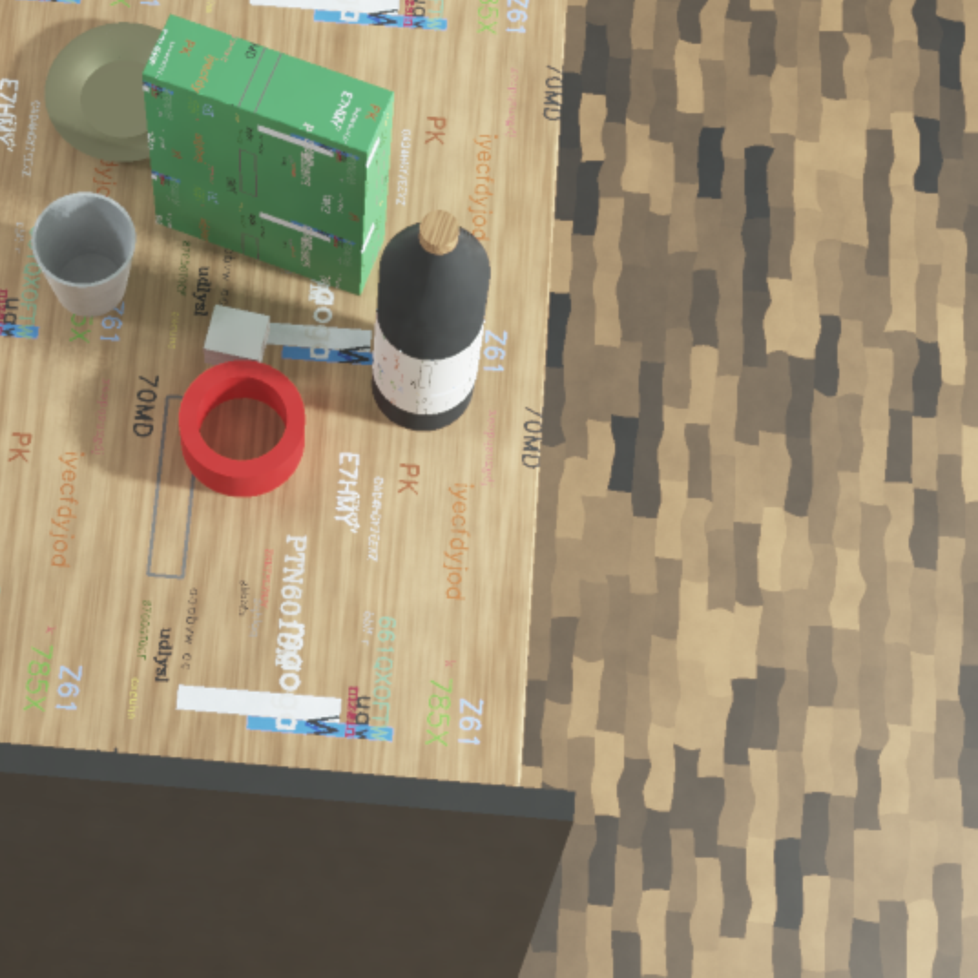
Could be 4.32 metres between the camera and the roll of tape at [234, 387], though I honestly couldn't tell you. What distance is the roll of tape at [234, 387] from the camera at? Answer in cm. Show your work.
Real span ≈ 10.4 cm
Endpoints: (179, 428), (303, 428)
Span in pixels = 303 - 179 = 124 px
Focal length ≈ 2980 px
Depth = focal length × real span / span in pixels = 2980 × 10.4 / 124 = 249.9 cm
